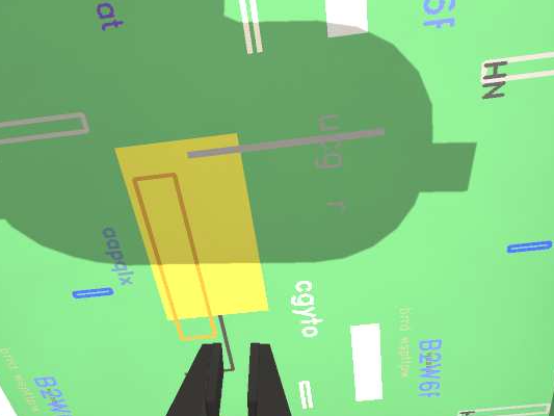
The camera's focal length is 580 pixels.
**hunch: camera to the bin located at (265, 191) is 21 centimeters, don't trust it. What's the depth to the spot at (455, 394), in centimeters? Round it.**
24

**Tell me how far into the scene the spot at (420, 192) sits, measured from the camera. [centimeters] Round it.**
19

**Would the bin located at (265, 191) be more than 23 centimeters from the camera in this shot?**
no

